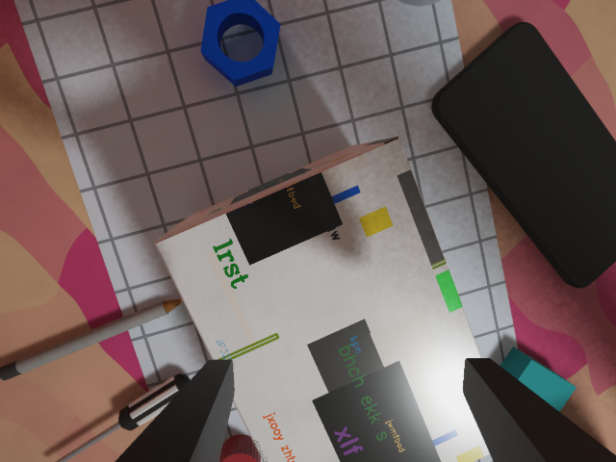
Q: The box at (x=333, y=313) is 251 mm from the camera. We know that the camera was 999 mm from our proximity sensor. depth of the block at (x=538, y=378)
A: That's 382 mm.
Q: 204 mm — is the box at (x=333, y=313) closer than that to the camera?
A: Nope
